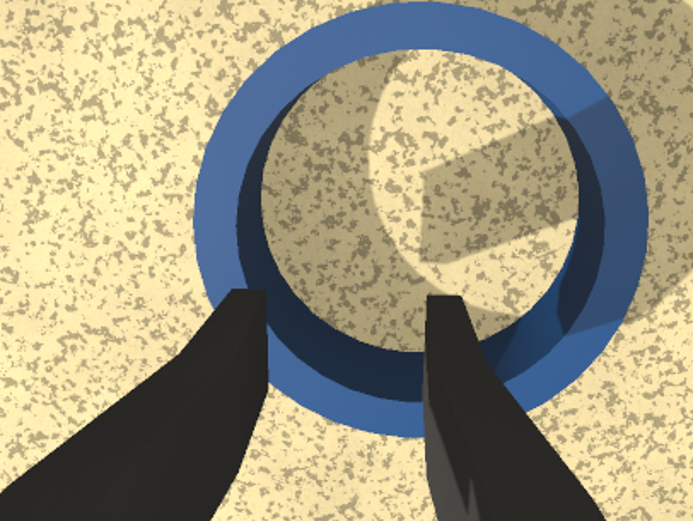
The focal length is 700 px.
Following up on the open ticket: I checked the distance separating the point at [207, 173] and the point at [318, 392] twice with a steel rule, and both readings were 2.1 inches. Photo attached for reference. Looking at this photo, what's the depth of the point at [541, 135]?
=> 6.2 inches
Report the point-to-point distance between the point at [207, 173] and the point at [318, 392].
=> 2.1 inches
